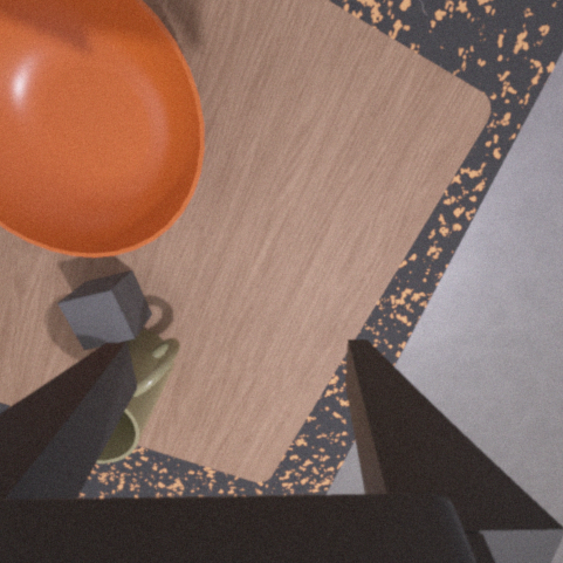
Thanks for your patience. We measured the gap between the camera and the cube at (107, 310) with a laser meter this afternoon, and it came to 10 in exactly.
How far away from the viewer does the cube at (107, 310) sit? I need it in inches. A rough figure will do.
10 in.
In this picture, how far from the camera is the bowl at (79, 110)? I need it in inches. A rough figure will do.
10 in.
